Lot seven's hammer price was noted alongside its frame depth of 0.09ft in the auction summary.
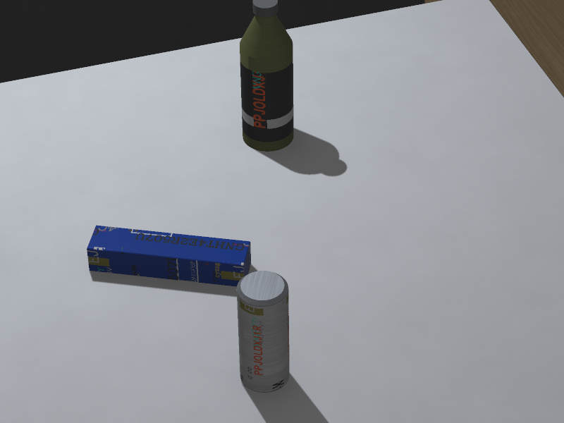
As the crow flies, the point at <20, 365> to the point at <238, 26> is 3ft.
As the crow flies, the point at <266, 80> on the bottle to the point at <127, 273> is 1ft.
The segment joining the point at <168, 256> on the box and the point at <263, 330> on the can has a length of 0.7ft.
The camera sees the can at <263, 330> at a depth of 5.5ft.
